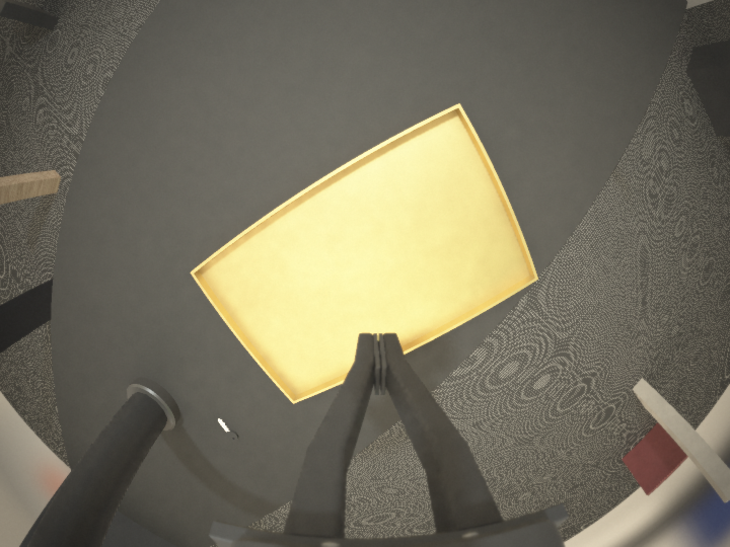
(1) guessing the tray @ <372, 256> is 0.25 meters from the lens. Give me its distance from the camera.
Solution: 0.269 meters
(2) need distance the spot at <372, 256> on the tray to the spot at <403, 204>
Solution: 0.054 meters
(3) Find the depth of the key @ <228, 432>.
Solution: 0.346 meters
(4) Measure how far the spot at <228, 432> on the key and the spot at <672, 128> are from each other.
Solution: 1.998 meters
